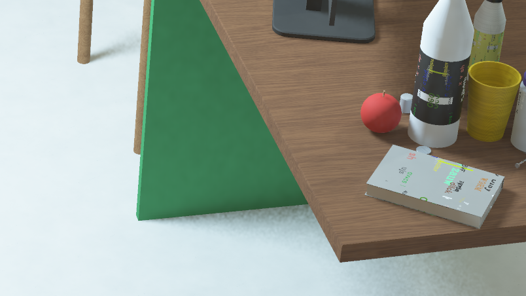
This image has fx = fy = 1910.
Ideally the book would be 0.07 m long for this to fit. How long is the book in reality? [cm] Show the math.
Depth ~ 275.2 cm
Endpoints: (376, 168), (493, 203)
Span in pixels = sqrt((493 - 376)**2 + (203 - 168)**2) = 122 px
Real span = depth * span in pixels / focal length = 275.2 * 122 / 1910 = 17.6 cm
